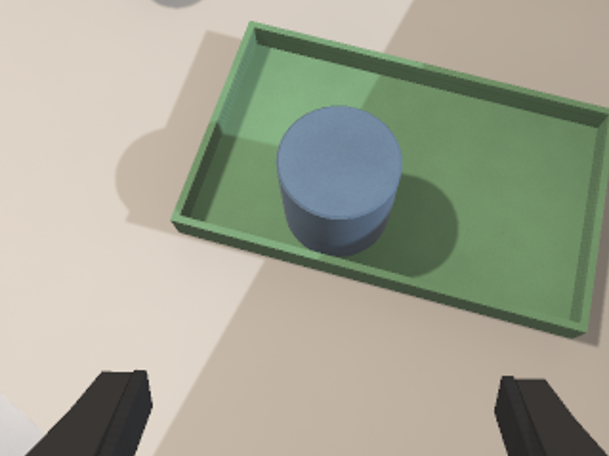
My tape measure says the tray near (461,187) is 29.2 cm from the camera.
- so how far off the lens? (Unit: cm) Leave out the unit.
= 29.2
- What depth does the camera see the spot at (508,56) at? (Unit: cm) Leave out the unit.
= 32.2
